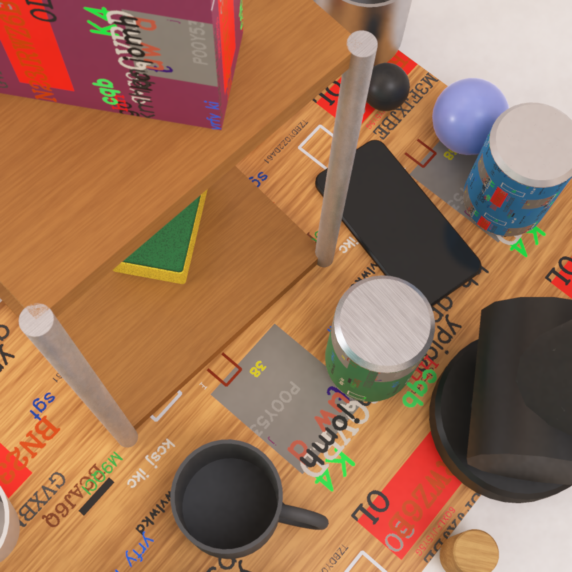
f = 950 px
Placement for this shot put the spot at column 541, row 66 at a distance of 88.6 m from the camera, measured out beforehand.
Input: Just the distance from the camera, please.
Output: 88.6 m can't be right. It looks like about 88.6 cm.
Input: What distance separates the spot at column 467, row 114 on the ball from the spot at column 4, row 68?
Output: about 44.3 cm
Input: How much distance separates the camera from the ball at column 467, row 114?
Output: about 79.7 cm
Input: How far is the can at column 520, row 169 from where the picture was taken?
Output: about 72.8 cm
